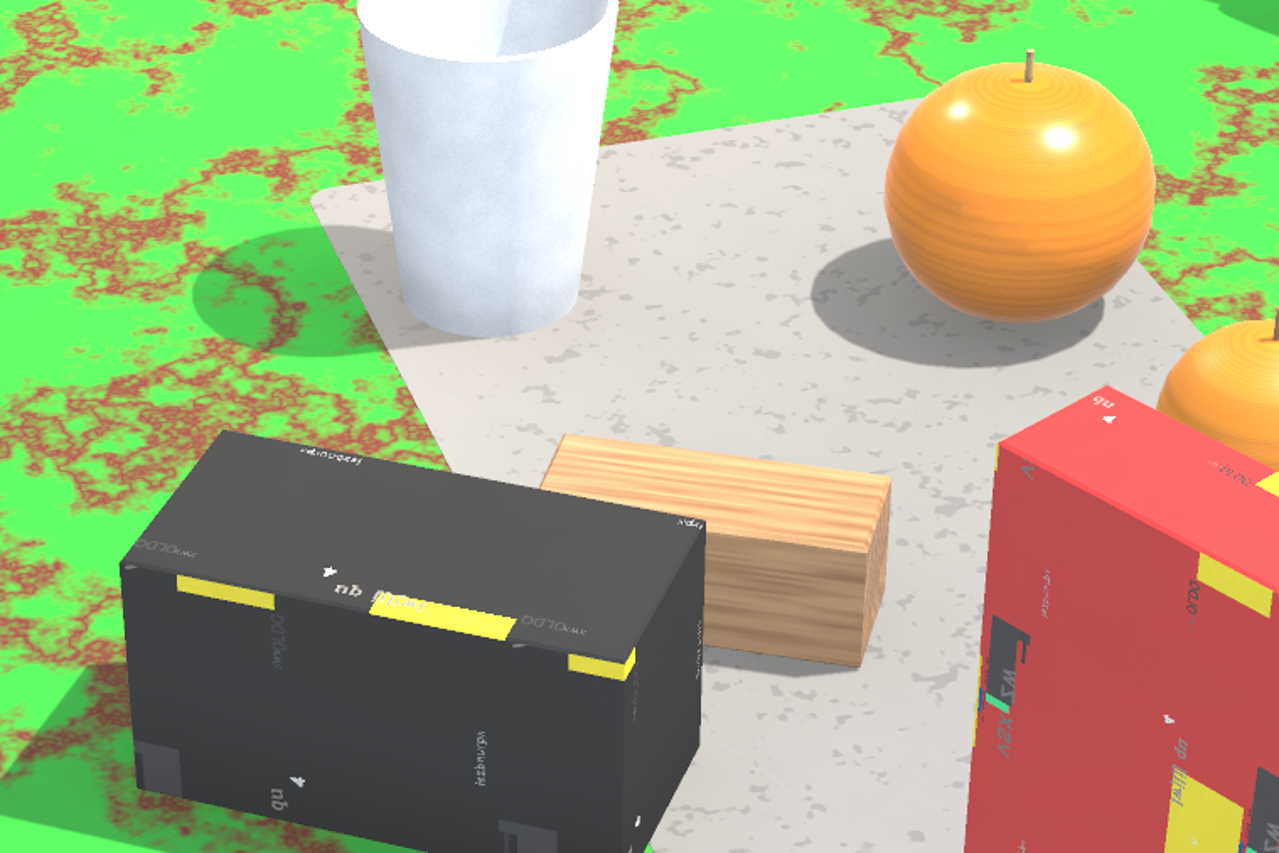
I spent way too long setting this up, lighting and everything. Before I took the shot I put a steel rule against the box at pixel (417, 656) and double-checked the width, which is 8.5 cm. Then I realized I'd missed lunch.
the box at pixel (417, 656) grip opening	8.5 cm
